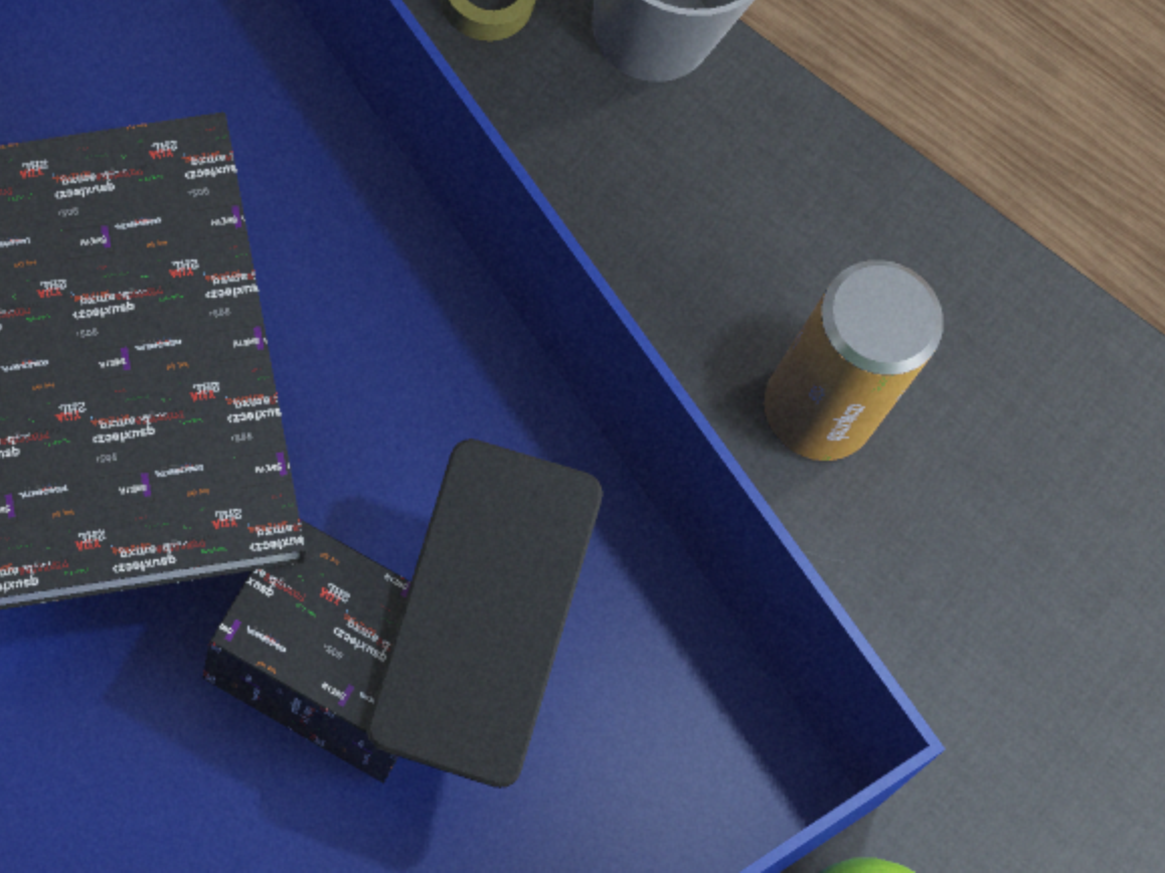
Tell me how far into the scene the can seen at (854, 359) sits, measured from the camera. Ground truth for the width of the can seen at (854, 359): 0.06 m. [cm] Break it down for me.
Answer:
True span = 6.0 cm (from the question)
Edges: (803, 328), (900, 393)
Apparent span = √((900 − 803)² + (393 − 328)²) = 117 px
Focal length ≈ 3280 px
Distance from the camera = focal length × true span / apparent span = 3280 × 6.0 / 117 = 168.2 cm
